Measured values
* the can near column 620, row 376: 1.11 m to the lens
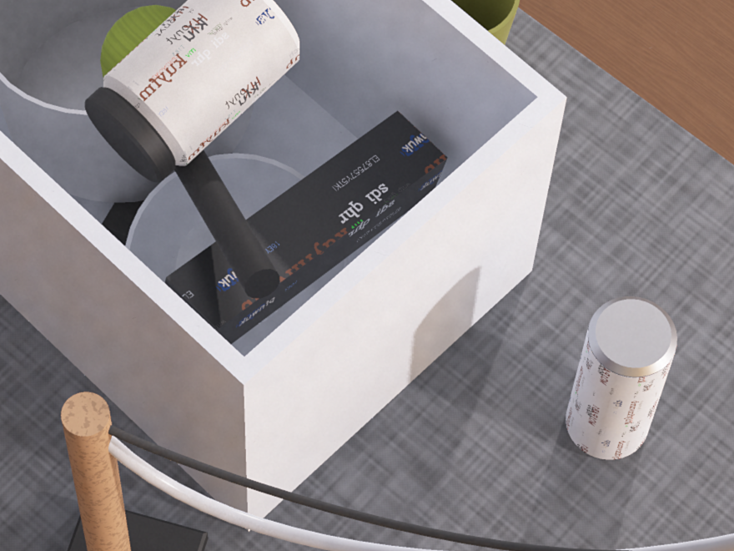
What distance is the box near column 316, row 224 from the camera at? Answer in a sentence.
The camera sees the box near column 316, row 224 at a depth of 1.14 m.
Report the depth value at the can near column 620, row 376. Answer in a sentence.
The can near column 620, row 376 sits 1.11 m from the camera.
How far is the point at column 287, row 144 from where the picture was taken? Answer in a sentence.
Measured from the camera, the point at column 287, row 144 is 1.27 m away.
